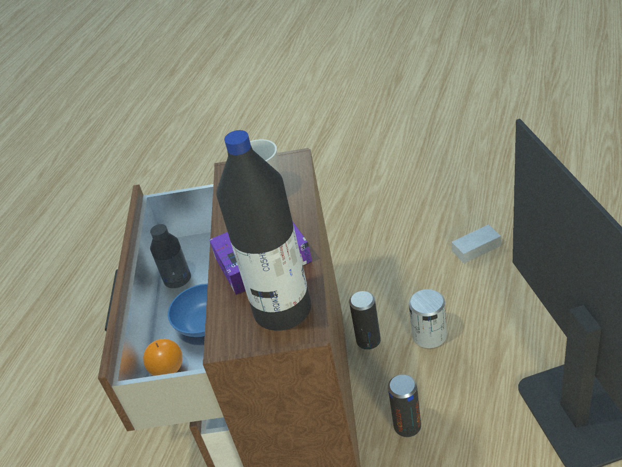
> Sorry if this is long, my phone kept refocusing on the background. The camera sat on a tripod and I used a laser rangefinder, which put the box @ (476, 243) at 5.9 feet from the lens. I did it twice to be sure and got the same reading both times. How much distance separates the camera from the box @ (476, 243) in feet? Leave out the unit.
5.9
